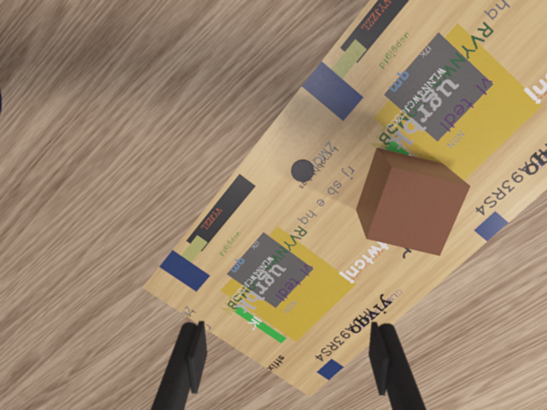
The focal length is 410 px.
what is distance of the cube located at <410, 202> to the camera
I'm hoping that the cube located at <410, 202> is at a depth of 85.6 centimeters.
30.3 centimeters.
